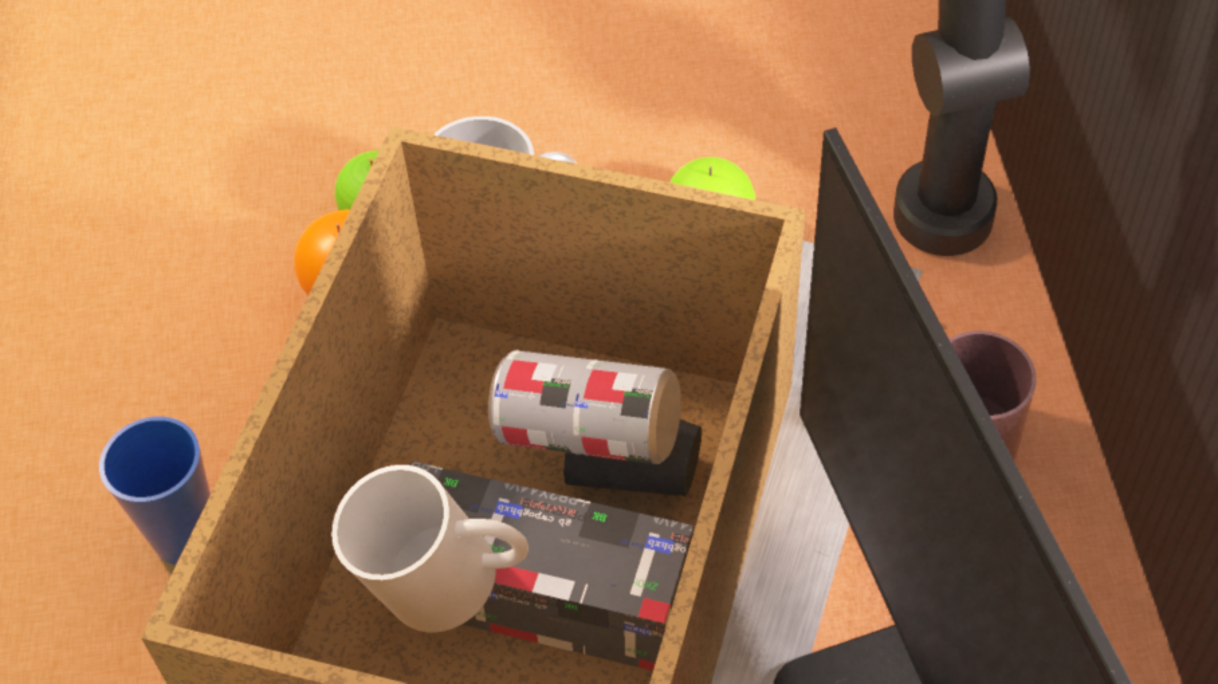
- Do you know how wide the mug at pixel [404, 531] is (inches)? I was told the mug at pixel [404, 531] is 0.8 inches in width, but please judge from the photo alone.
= 2.9
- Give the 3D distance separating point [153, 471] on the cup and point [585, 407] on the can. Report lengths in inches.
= 12.7
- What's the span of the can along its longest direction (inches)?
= 5.2
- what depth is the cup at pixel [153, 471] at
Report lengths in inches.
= 49.9
